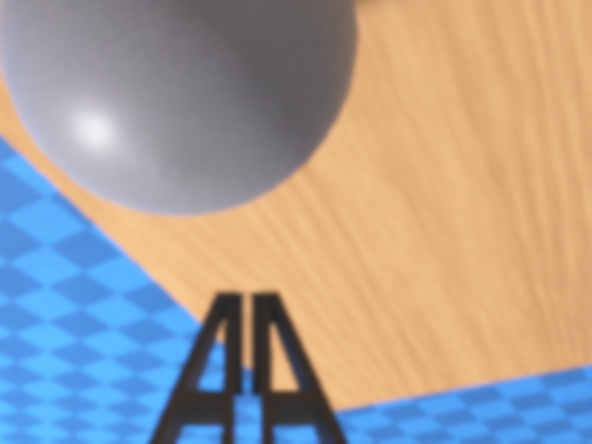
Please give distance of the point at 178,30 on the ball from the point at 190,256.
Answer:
~14.6 cm
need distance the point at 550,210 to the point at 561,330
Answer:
They're about 7.9 cm apart.
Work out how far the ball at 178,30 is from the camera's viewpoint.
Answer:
I'd estimate 9.7 cm.
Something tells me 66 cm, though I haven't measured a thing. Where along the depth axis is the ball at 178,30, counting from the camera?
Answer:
The depth is 9.7 cm.
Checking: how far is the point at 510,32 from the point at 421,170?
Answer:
Close to 4.9 cm.
